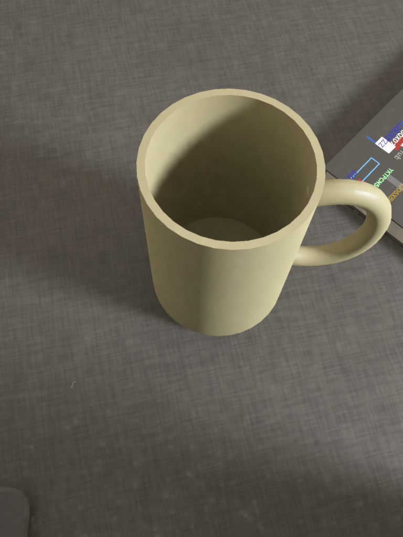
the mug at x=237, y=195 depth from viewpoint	0.284 metres.
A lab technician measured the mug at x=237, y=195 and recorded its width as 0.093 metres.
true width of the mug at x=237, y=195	0.093 metres.
